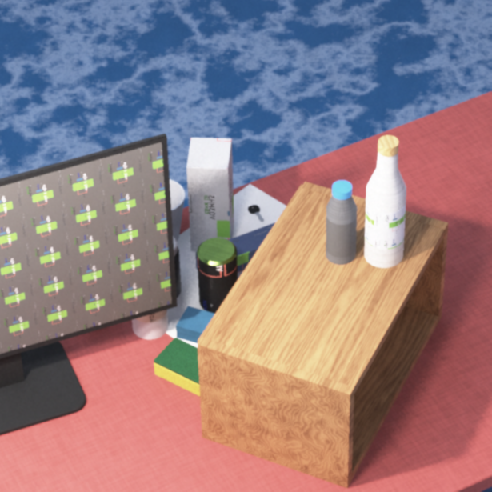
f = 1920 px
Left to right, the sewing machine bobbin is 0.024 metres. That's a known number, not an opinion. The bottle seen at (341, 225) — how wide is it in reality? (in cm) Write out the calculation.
Depth ~ 293.0 cm
Edge pixels: (326, 222), (356, 222)
Size in the image = 356 - 326 = 30 px
Real size = depth * size in the image / focal length = 293.0 * 30 / 1920 = 4.6 cm
